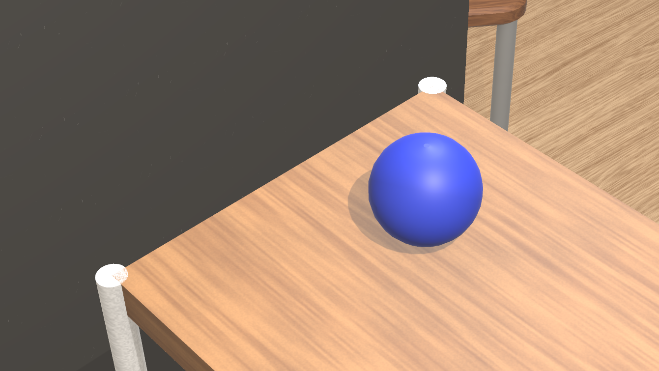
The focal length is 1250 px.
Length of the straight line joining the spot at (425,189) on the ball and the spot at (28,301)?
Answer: roughly 13.8 in
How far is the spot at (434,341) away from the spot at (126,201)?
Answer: roughly 13.1 in
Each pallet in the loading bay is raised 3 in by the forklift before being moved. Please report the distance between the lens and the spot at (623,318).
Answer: roughly 16.3 in
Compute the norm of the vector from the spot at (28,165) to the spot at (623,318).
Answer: roughly 13.6 in
